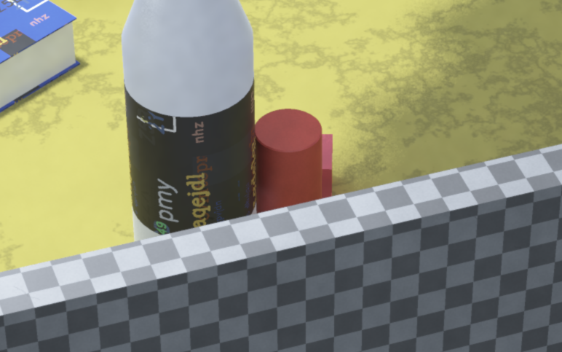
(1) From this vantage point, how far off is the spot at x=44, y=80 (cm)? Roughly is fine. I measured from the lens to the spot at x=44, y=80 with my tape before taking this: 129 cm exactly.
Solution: It's 129 cm.
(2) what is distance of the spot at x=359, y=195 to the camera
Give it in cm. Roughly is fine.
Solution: Depth: 82 cm.
